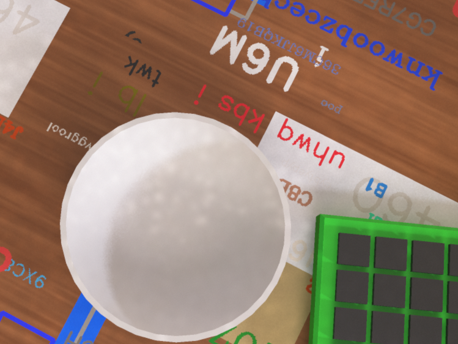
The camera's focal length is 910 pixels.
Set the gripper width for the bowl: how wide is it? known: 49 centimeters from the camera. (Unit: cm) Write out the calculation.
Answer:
Distance from the camera: about 49.0 cm (from the question)
Edge pixels: (93, 145), (256, 308)
Size in pixels = sqrt((256 - 93)^2 + (308 - 145)^2) = 231 px
Real size = distance from the camera * size in pixels / focal length = 49.0 * 231 / 910 = 12.4 cm
